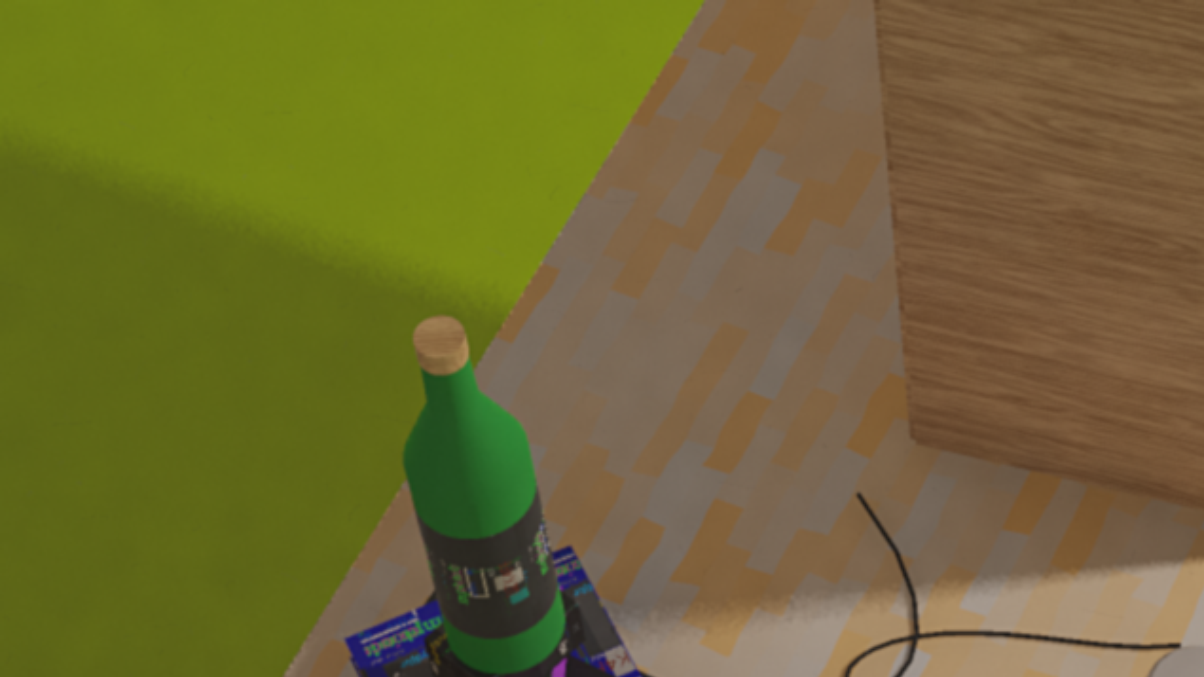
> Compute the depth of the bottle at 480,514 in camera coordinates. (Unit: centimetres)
approx. 261 centimeters
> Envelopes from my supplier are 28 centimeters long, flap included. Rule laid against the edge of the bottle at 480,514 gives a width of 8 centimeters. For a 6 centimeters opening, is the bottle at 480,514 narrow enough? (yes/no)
no
